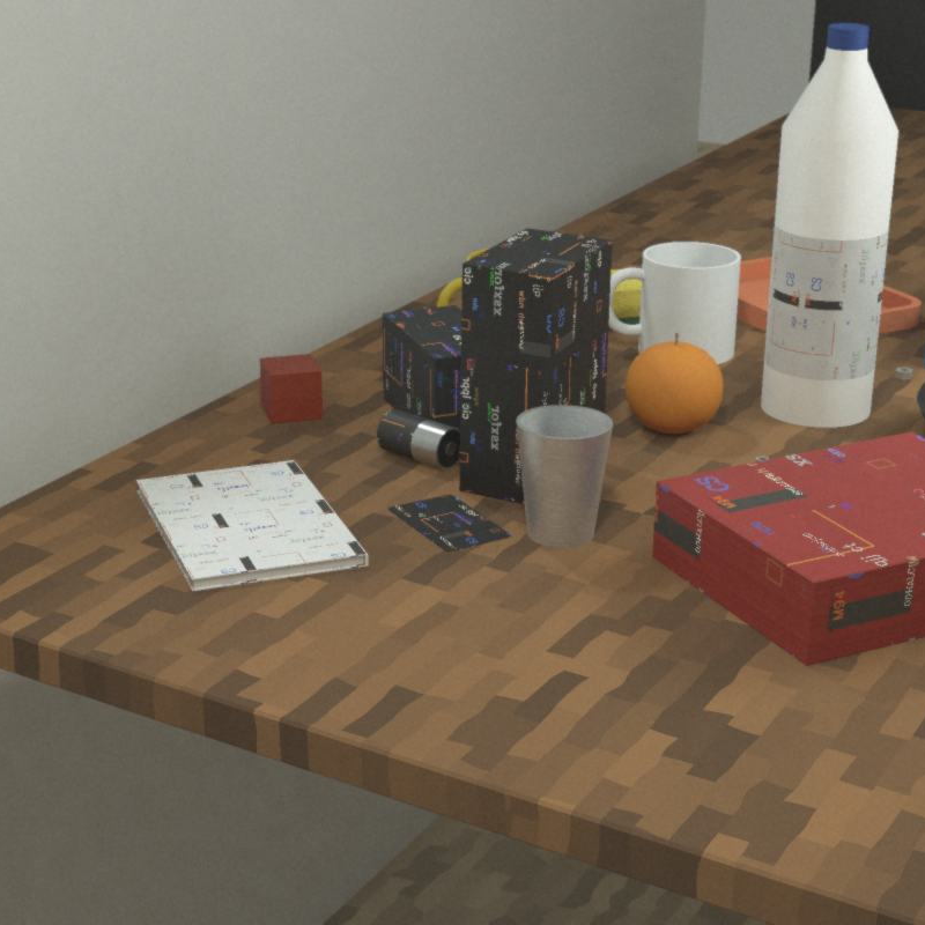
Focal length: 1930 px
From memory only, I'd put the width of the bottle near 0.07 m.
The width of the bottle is 0.09 m.
